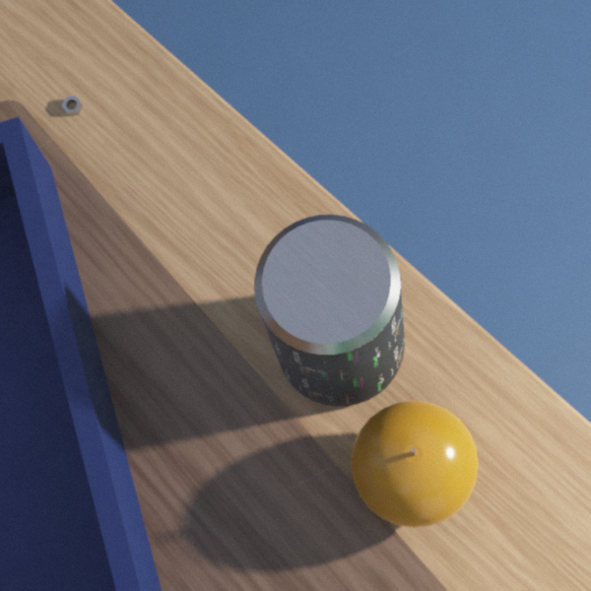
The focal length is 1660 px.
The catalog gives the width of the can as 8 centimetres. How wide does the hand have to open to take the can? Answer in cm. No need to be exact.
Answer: 8 centimetres, going by the figure you gave.
